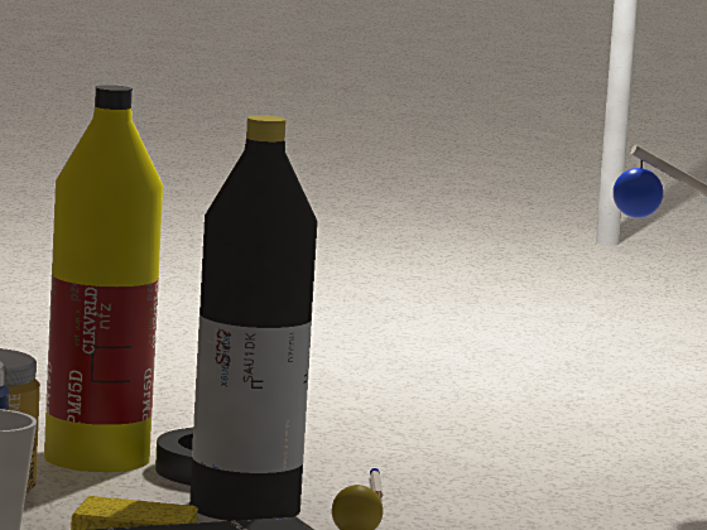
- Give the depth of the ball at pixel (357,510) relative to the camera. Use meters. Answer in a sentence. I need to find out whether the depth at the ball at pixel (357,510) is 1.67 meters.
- The range from the camera to the ball at pixel (357,510) is 2.28 meters.
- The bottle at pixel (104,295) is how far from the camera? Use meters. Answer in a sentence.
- The range from the camera to the bottle at pixel (104,295) is 2.41 meters.
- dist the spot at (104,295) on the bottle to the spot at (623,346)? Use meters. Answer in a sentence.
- The straight-line distance between the spot at (104,295) on the bottle and the spot at (623,346) is 0.79 meters.
